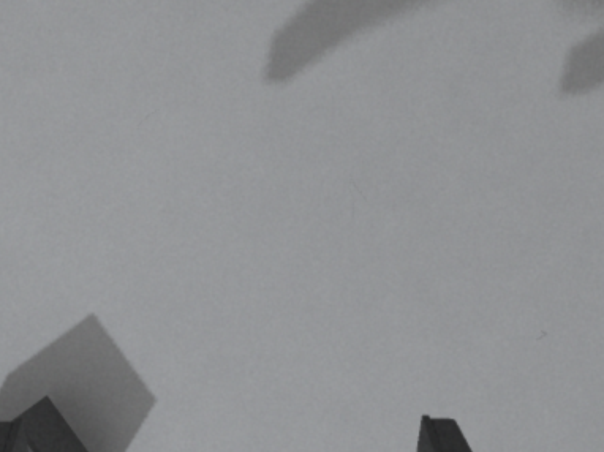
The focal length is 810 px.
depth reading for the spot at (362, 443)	20 cm
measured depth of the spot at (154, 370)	20 cm
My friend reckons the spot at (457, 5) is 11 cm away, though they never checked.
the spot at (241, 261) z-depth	20 cm
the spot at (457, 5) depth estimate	20 cm
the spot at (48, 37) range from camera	20 cm
